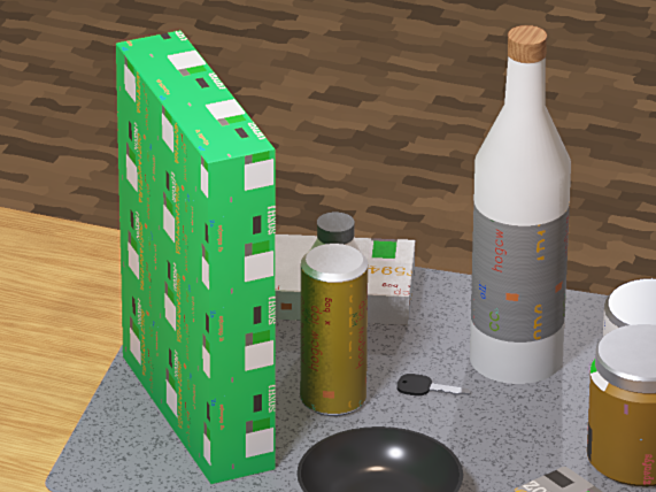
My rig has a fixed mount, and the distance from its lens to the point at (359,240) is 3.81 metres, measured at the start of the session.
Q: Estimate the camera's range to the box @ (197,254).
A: Approx. 3.47 metres
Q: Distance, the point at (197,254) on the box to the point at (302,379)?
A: Approx. 0.21 metres
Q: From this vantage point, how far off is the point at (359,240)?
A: 3.81 metres
